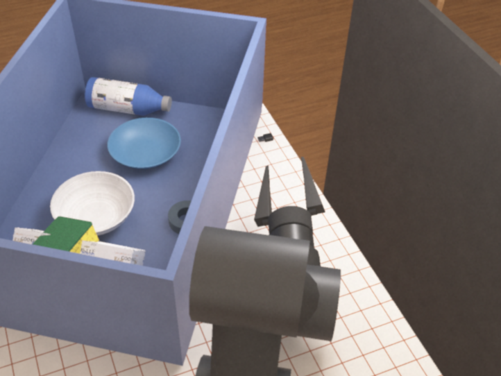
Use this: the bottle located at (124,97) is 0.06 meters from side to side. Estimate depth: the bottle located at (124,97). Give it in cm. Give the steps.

Actual span: about 6.0 cm (given)
Opposite edges: (126, 113), (130, 82)
Apparent span = sqrt((130 - 126)^2 + (113 - 82)^2) = 31 px
Focal length: about 650 px
Distance = focal length * actual span / apparent span = 650 * 6.0 / 31 = 125.8 cm
